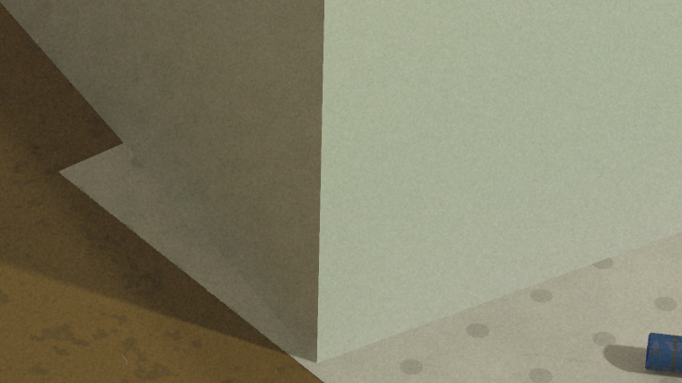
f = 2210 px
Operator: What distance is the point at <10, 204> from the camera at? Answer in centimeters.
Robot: Maybe 67.6 cm.
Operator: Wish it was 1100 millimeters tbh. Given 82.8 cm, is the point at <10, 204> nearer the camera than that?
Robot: Yes.
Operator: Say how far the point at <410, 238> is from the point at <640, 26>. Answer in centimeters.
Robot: They're about 8.7 cm apart.
